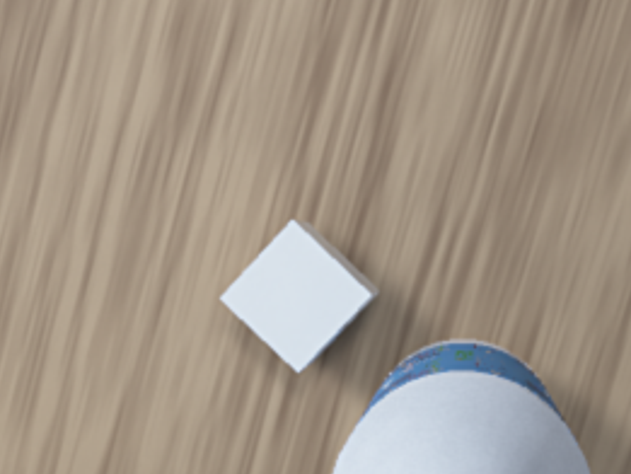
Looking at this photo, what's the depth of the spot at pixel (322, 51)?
14.3 inches
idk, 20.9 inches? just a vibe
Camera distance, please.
14.3 inches
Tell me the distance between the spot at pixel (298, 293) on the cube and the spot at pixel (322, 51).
3.2 inches
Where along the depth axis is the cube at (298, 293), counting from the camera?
13 inches
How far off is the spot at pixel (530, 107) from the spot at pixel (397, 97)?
1.7 inches
